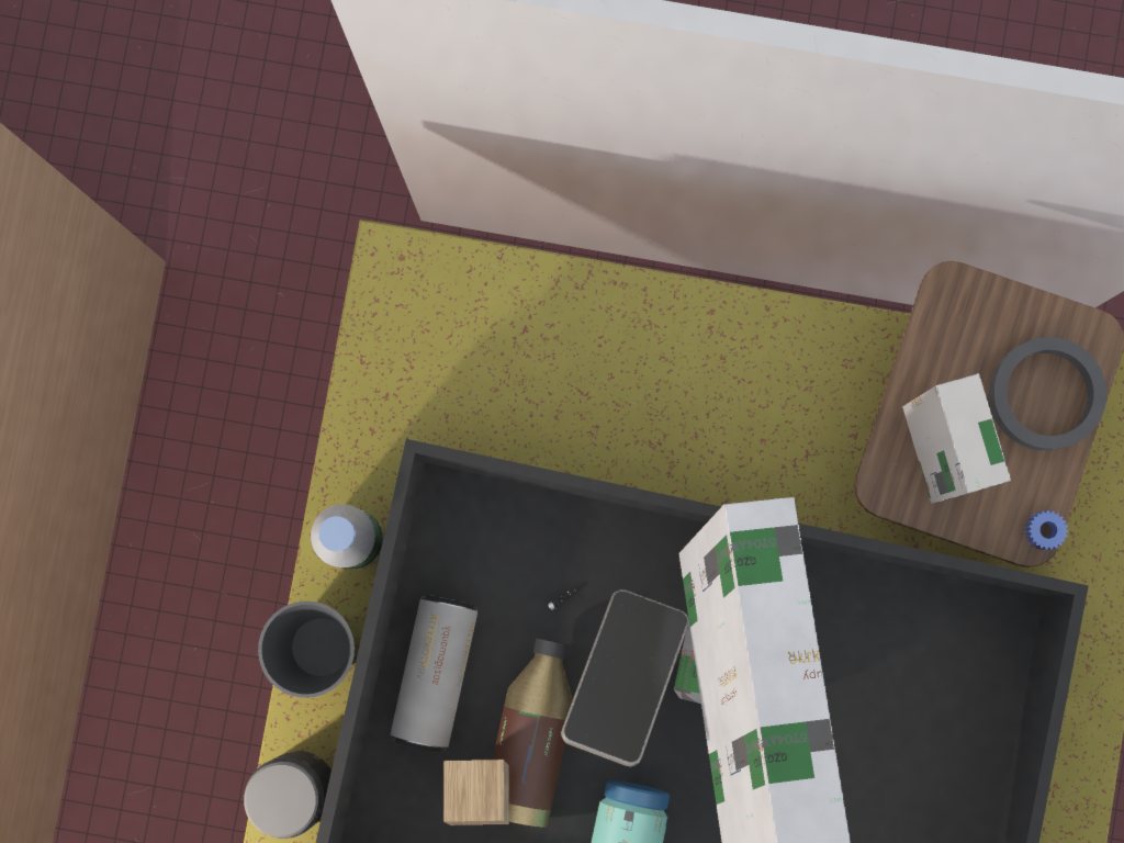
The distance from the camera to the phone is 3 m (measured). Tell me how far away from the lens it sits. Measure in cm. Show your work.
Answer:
Depth = 300.0 cm (from the question)
There's nothing to calculate: the depth is 300.0 cm.
